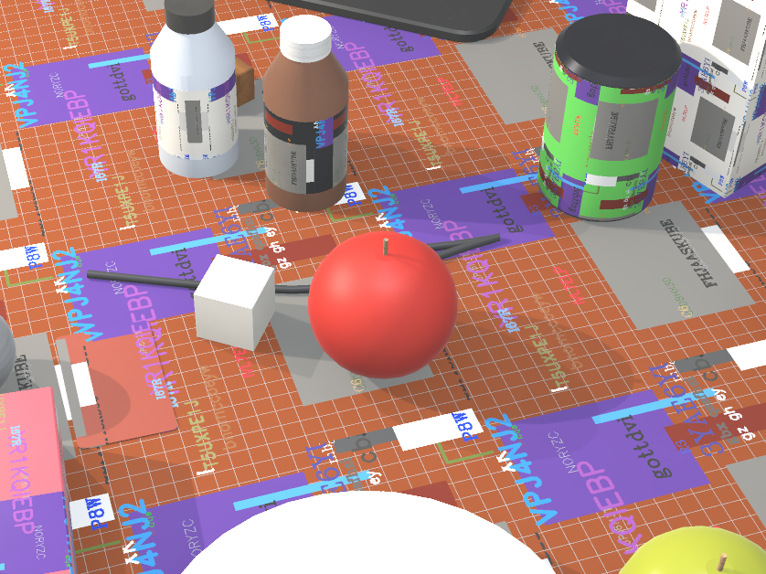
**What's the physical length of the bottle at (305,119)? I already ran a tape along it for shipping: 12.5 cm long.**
12.5 cm.

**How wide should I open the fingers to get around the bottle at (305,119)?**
5.1 cm.

